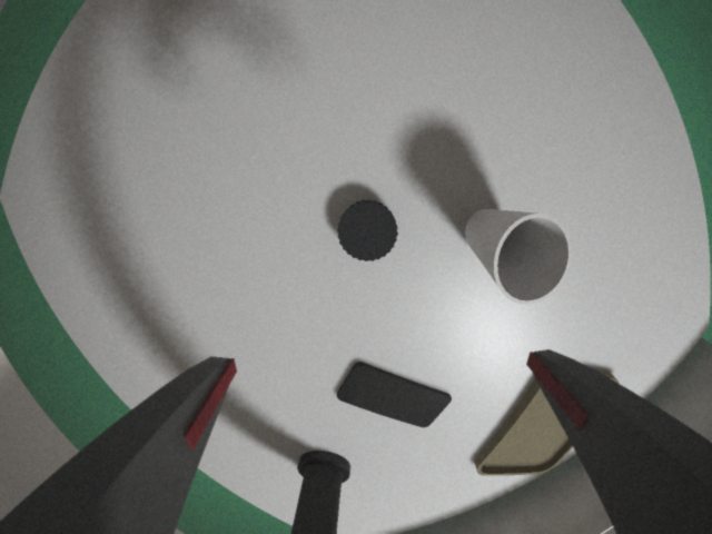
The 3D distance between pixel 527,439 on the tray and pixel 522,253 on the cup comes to 0.367 metres.
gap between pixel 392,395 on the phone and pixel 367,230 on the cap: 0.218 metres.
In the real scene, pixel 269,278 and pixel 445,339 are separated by 0.217 metres, point to point.
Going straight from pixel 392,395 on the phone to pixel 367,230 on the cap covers 0.218 metres.
